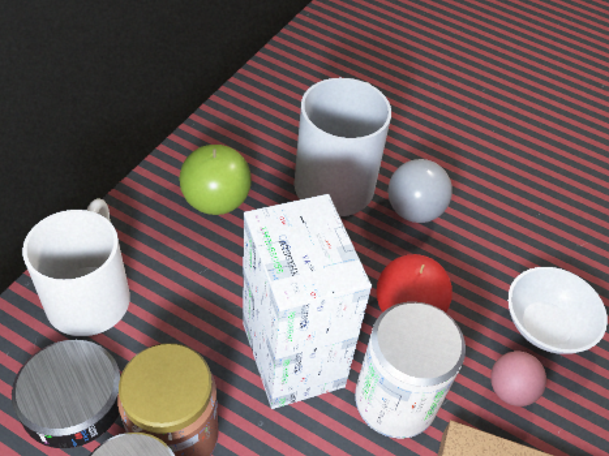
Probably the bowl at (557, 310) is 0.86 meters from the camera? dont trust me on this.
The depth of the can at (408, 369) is 0.54 meters.
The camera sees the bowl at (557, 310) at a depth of 0.71 meters.
